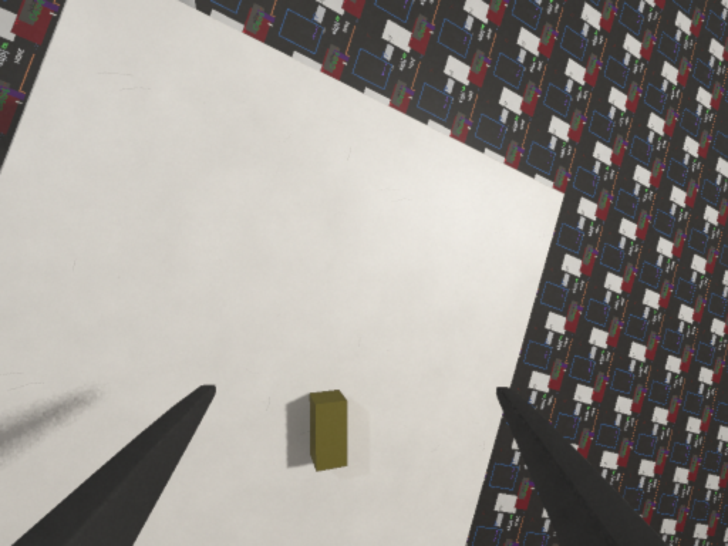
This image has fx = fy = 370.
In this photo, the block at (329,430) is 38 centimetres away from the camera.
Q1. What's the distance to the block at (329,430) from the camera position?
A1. The answer is 38 centimetres.

